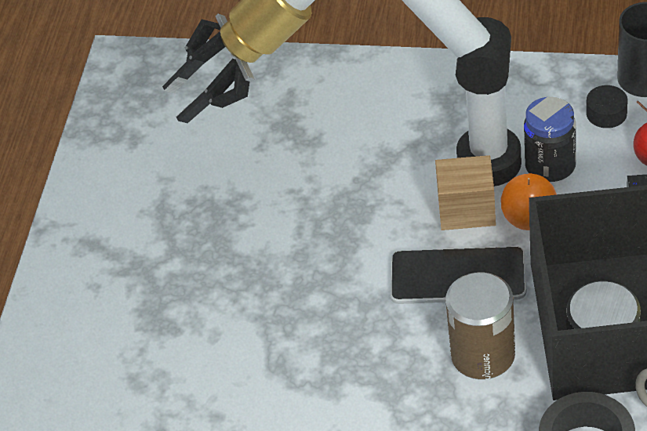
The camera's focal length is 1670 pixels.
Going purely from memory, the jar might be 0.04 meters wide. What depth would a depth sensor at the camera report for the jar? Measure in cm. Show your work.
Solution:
True size ~ 6.2 cm
Endpoints: (525, 139), (576, 139)
Apparent size = 576 - 525 = 51 px
Distance = focal length * true size / apparent size = 1670 * 6.2 / 51 = 203.0 cm
